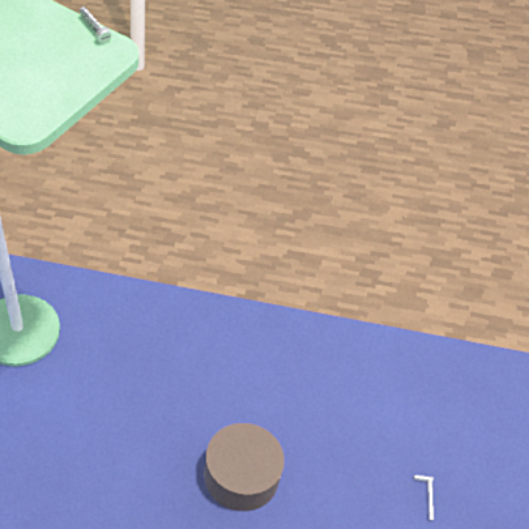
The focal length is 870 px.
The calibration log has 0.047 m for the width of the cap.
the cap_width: 0.047 m
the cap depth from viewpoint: 0.532 m
